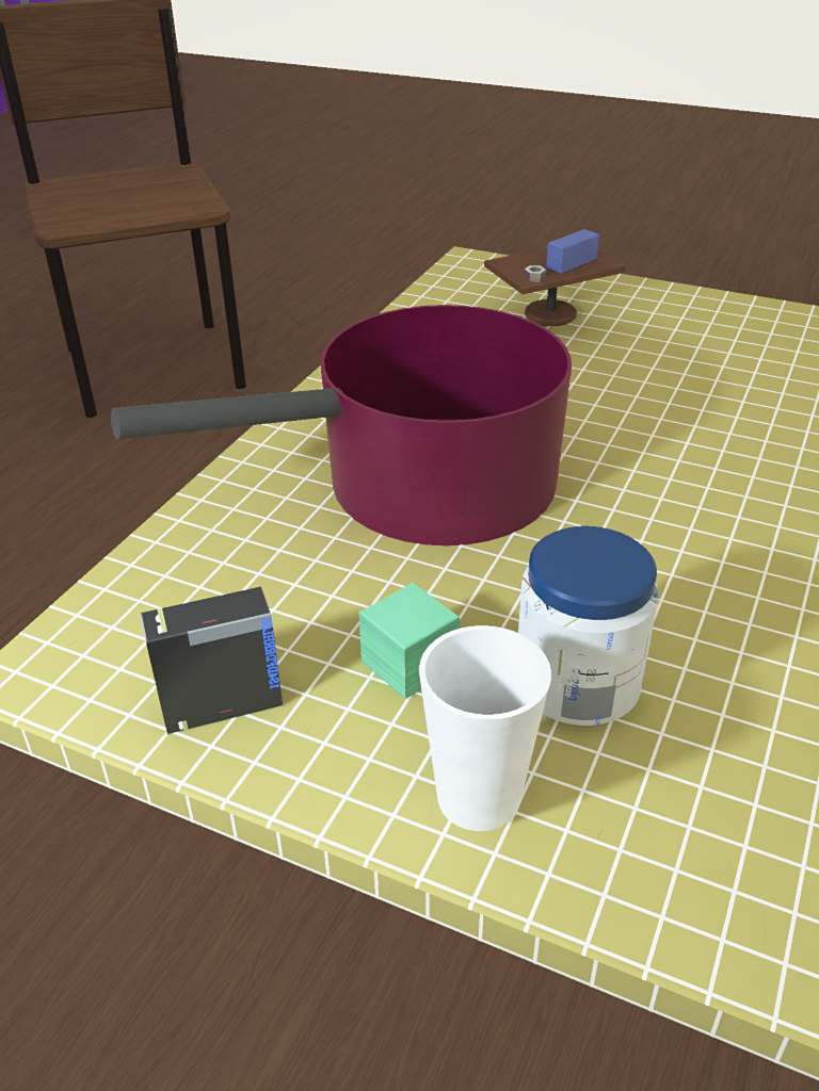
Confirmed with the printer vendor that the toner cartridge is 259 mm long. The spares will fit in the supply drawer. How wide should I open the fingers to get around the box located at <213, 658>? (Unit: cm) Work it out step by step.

Distance ~ 62.7 cm
Edge pixels: (153, 673), (274, 646)
Size in pixels = sqrt((274 - 153)**2 + (673 - 646)**2) = 124 px
Focal length ~ 1010 px
True size = distance * size in pixels / focal length = 62.7 * 124 / 1010 = 7.7 cm
